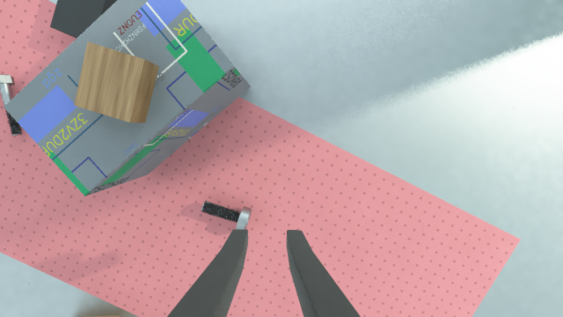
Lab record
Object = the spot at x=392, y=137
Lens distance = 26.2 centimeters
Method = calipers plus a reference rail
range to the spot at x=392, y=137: 26.2 centimeters
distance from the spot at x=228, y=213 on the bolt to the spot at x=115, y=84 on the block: 14.5 centimeters
